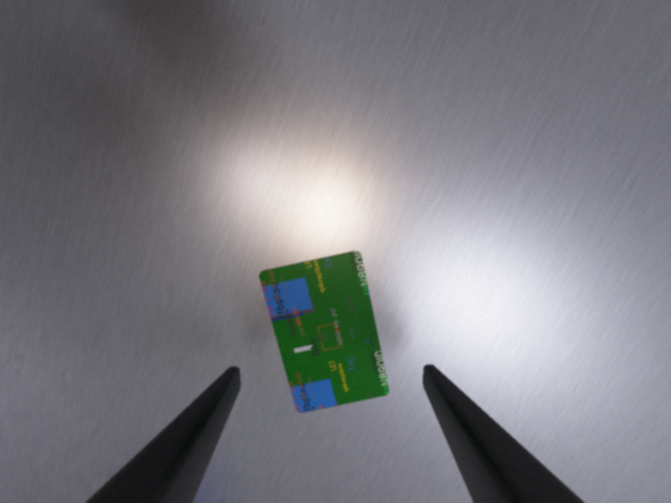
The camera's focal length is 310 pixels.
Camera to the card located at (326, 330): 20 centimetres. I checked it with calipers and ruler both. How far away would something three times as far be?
60 centimetres.
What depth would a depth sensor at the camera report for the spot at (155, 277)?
19 centimetres.
